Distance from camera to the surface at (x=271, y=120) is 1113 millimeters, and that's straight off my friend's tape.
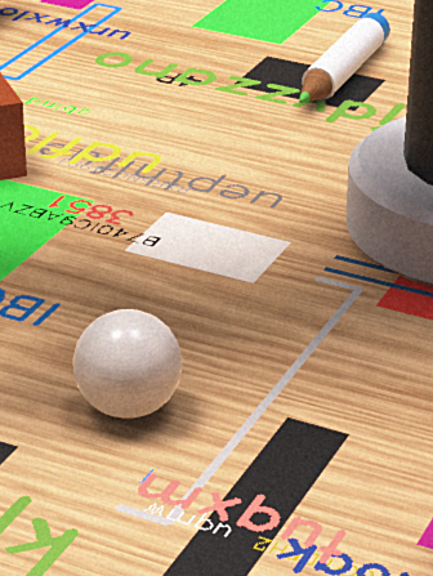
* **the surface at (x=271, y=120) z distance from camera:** 1113 millimeters
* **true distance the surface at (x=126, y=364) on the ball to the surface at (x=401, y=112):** 397 millimeters
